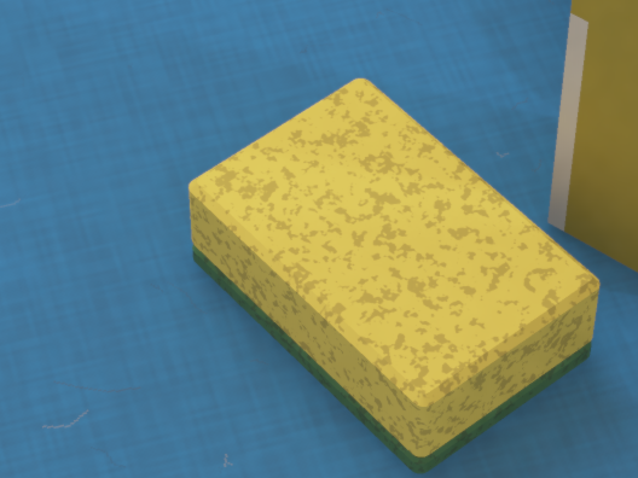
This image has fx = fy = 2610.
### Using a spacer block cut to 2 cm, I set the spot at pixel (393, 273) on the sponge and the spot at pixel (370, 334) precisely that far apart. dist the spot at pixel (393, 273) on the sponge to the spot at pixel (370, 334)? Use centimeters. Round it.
2 cm

